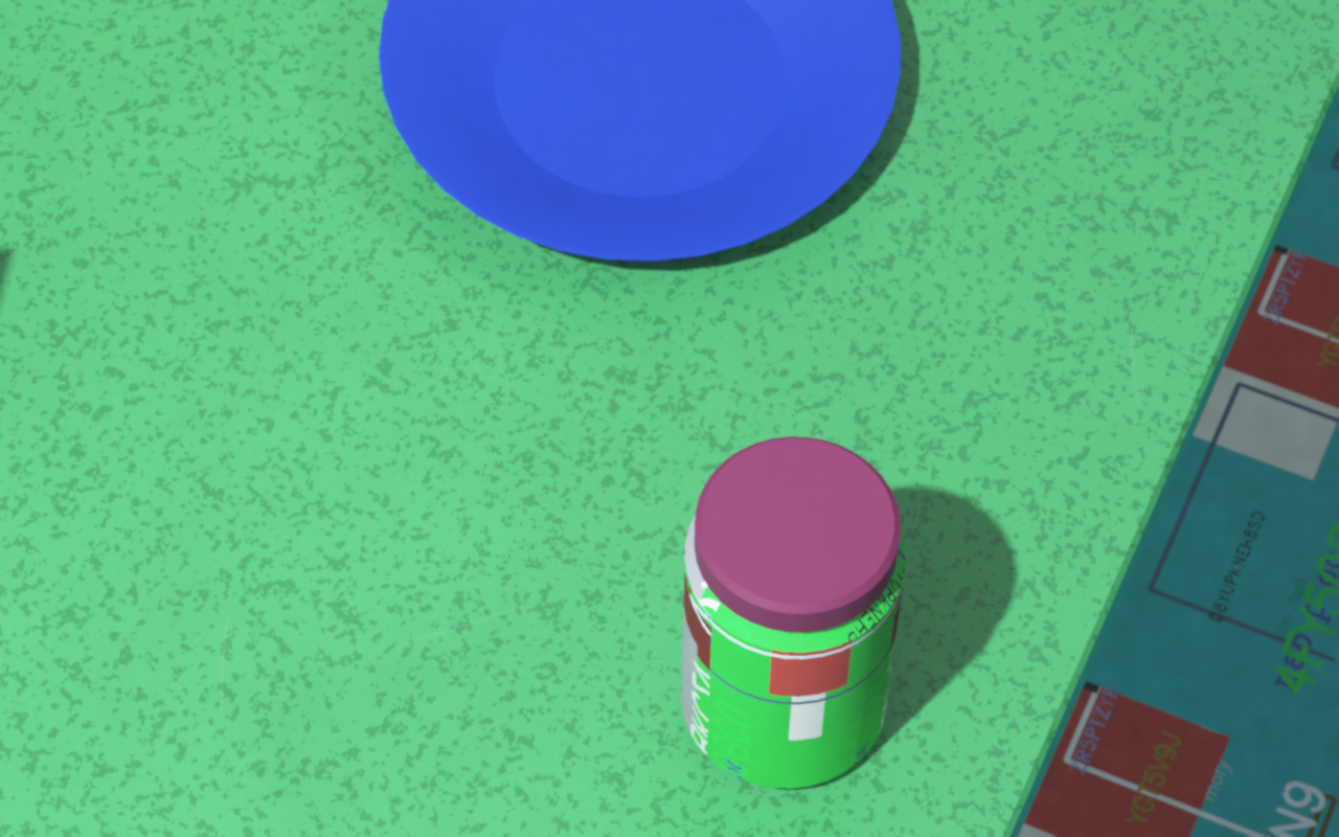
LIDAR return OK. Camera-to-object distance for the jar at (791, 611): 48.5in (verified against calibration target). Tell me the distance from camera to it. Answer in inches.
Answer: The depth is 48.5in.
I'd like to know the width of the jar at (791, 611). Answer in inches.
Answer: 3.1in wide.
